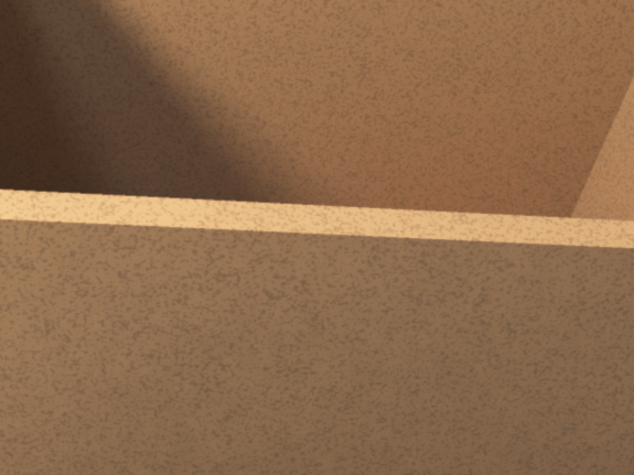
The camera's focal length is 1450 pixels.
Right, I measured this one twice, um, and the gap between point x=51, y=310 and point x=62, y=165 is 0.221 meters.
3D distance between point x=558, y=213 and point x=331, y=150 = 0.116 meters.
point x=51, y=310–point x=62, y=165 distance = 0.221 meters.
